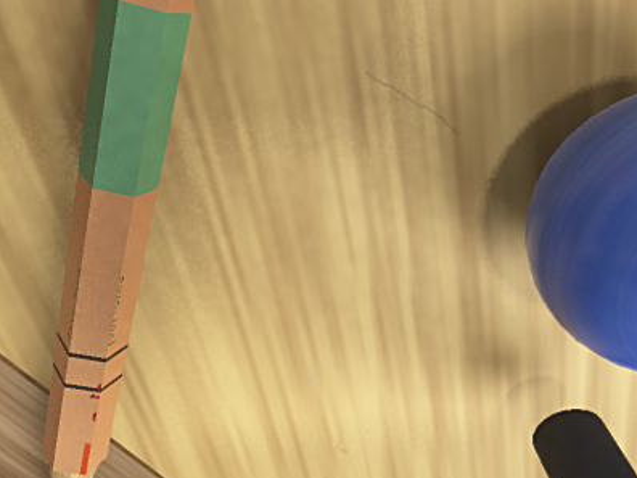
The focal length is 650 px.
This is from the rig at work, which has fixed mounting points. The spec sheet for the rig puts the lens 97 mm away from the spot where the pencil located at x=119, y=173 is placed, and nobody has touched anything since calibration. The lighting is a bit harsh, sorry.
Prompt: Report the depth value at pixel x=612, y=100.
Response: 117 mm

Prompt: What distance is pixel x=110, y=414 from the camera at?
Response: 122 mm

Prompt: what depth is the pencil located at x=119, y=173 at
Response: 97 mm

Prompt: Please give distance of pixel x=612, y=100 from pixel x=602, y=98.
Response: 2 mm

